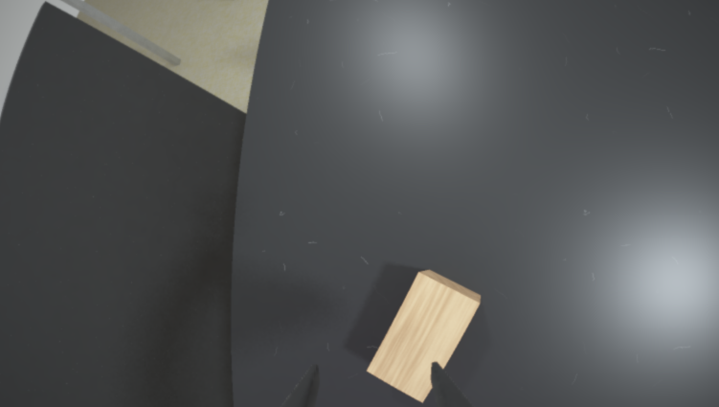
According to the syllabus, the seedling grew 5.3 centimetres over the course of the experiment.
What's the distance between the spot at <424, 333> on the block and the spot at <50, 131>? 54.8 centimetres
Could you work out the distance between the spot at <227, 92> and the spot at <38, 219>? 143.6 centimetres
